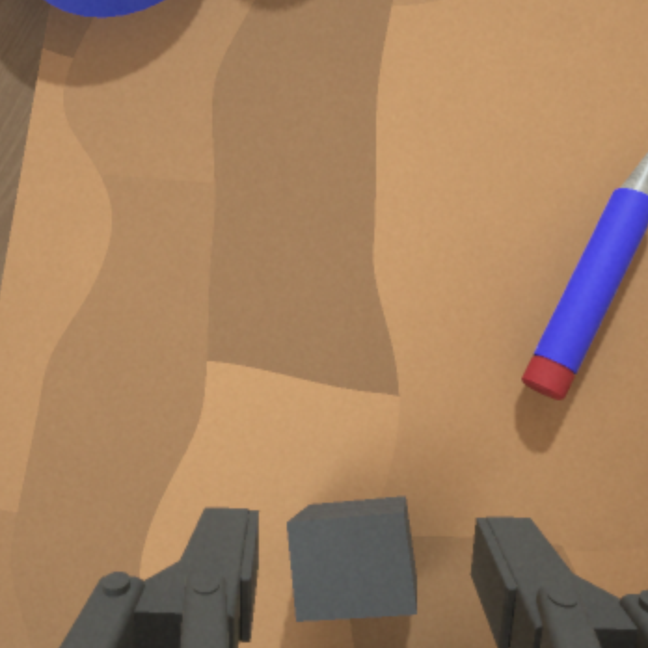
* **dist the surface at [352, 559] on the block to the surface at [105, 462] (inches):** 4
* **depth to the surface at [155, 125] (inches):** 10
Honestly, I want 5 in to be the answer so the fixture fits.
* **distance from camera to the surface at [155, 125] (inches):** 10
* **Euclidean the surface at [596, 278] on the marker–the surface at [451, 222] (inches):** 2
